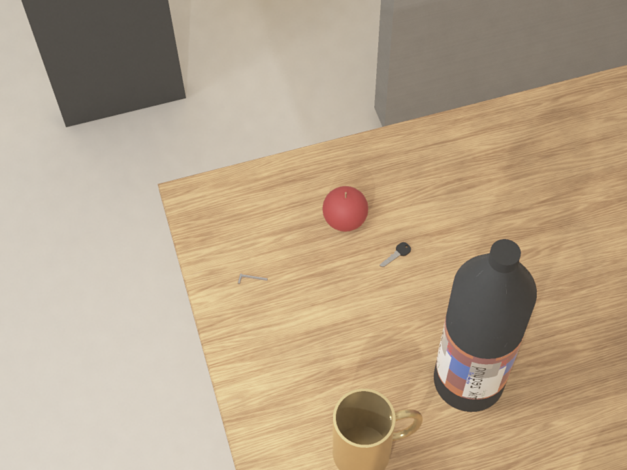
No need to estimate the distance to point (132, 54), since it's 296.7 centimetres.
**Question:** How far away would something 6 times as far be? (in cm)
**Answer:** 1780.2 centimetres

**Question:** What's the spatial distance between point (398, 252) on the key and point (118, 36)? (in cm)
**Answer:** 154.2 centimetres

